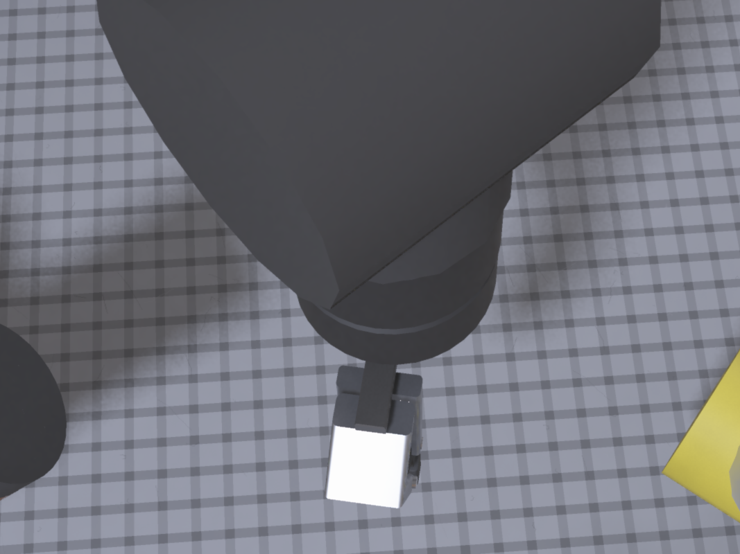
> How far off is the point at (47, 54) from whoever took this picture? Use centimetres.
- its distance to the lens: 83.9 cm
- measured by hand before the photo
The depth of the point at (47, 54) is 83.9 cm.
